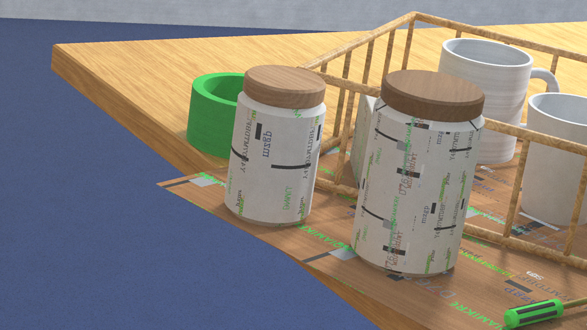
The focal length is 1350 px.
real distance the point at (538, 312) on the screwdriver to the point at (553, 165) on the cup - 19.4cm
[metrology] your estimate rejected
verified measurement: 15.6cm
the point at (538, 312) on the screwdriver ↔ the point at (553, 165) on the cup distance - 15.6cm
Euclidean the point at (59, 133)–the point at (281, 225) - 209.9cm
